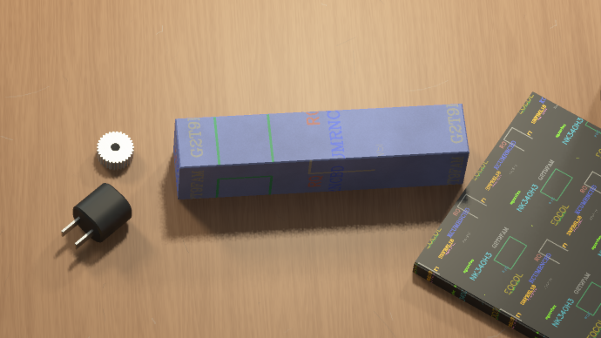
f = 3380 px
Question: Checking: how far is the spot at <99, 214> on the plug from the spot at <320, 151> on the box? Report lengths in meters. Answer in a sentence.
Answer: I'd say 0.15 m.

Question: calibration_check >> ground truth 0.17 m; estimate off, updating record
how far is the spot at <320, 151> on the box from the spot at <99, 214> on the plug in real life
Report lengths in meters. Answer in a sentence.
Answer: I'll go with the given 0.17 m.

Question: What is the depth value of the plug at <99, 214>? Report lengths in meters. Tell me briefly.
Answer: Depth: 2.49 m.

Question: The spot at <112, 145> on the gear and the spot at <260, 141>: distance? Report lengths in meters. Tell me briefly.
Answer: Straight line: 0.12 m.

